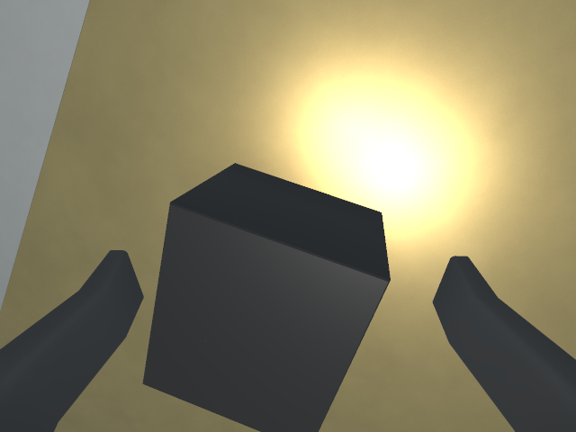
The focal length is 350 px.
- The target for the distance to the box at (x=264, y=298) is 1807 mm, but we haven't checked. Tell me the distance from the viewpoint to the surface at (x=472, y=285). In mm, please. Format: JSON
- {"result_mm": 94}
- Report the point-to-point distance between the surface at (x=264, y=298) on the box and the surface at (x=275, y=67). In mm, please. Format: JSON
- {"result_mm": 143}
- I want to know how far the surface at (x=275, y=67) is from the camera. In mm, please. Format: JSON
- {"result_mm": 221}
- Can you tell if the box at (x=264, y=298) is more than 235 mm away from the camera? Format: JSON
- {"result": false}
